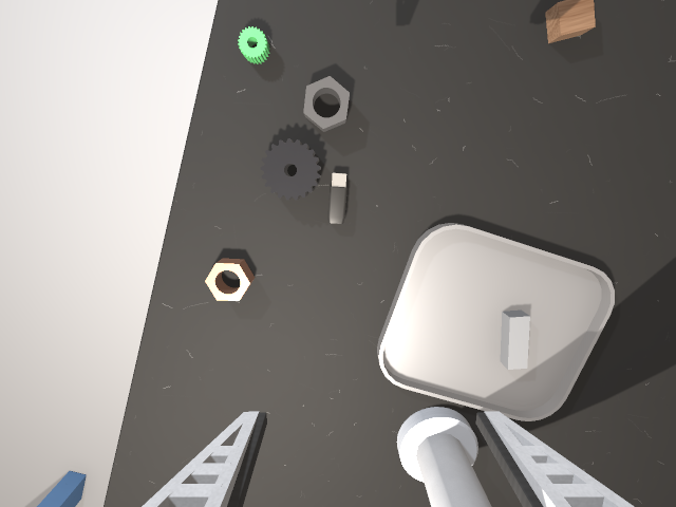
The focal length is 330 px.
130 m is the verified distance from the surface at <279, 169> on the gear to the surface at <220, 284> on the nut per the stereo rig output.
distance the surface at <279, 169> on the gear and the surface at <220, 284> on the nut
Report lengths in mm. Roughly 132 mm. The 130 m figure must have the wrong number or unit.
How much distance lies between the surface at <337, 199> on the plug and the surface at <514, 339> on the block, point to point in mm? 235 mm.
